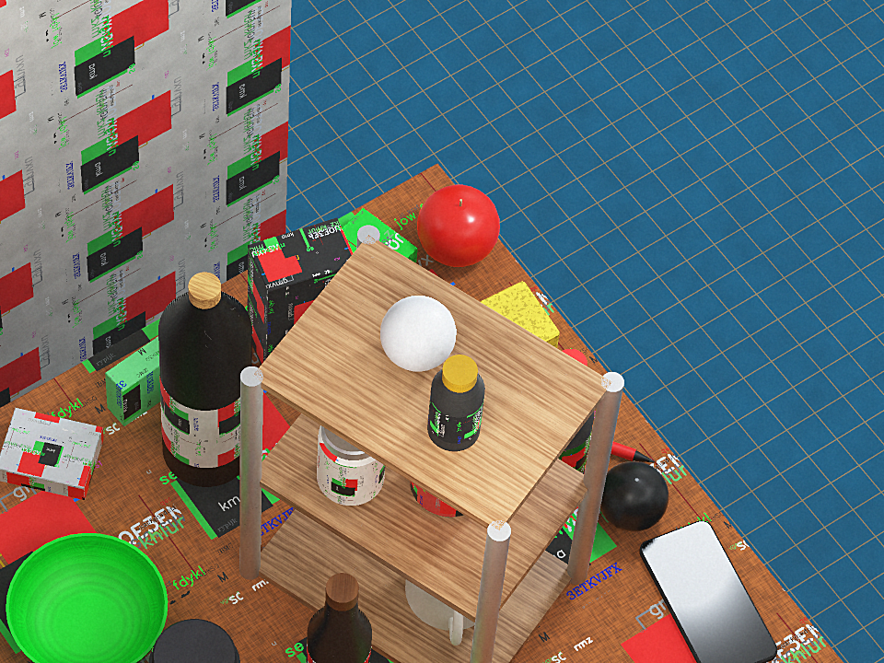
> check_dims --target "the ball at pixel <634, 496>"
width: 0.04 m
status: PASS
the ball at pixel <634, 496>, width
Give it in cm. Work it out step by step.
True size = 4.0 cm (from the question)
So the width is 4.0 cm.
